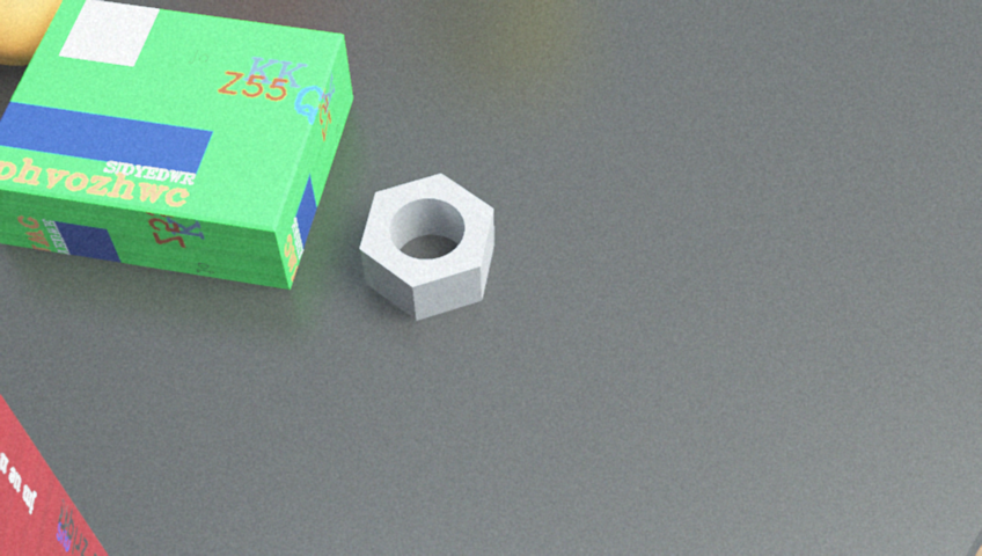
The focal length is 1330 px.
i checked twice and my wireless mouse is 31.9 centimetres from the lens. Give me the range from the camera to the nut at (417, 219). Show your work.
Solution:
Physical size ≈ 3.5 cm
Edges: (363, 266), (492, 228)
Size in pixels = √((492 - 363)² + (266 - 228)²) = 134 px
Distance = focal length × physical size / size in pixels = 1330 × 3.5 / 134 = 34.7 cm
